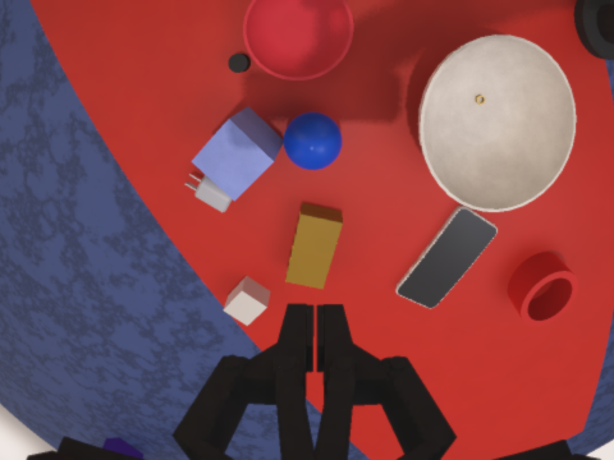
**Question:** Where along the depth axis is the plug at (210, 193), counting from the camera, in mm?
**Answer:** 354 millimetres

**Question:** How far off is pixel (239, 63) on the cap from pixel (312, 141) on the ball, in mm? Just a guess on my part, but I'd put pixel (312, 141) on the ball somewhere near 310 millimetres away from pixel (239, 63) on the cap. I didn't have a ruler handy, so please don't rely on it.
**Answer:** 108 millimetres

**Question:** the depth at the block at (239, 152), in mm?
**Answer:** 281 millimetres

